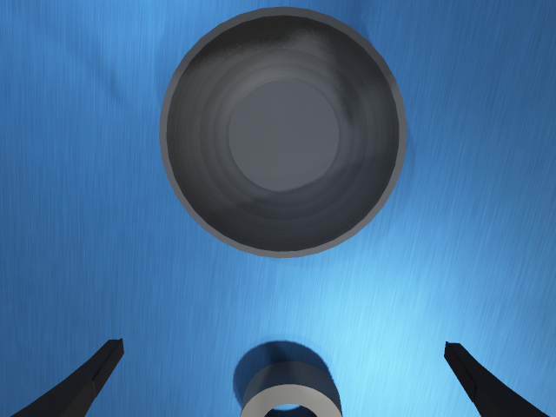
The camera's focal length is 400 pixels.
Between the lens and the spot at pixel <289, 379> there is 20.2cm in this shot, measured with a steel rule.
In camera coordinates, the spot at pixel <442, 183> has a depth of 19cm.
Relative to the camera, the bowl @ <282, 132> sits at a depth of 18.4cm.
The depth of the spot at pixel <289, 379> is 20.2cm.
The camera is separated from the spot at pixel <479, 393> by 9.5cm.
